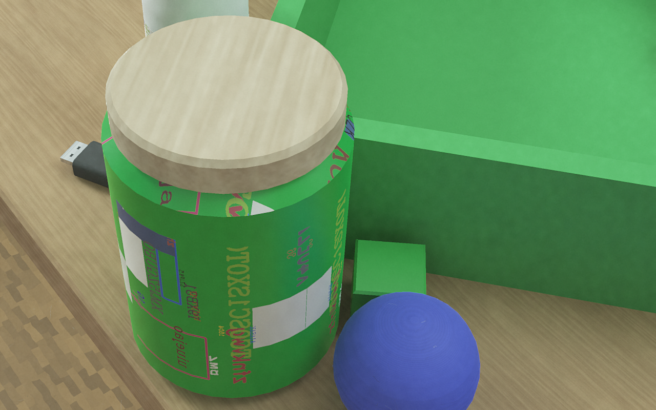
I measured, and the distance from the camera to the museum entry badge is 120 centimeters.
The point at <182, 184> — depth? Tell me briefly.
30.7 centimeters, roughly.
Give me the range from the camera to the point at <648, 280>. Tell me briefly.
The camera is 41.9 centimeters from the point at <648, 280>.
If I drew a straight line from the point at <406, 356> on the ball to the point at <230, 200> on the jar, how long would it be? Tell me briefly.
Close to 8.9 centimeters.
